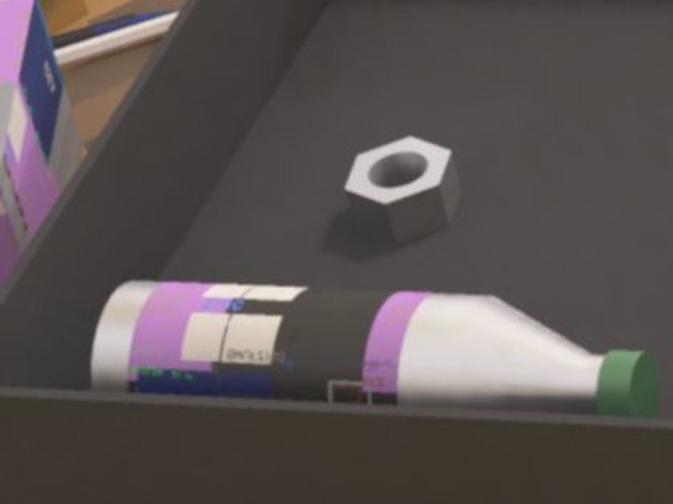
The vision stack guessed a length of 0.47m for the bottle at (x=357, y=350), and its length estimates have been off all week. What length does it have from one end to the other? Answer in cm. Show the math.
Distance ≈ 238.9 cm
Edge pixels: (96, 334), (654, 361)
Apparent span = √((654 − 96)² + (361 − 334)²) = 559 px
Focal length ≈ 6490 px
True span = distance × apparent span ÷ focal length = 238.9 × 559 ÷ 6490 = 20.6 cm
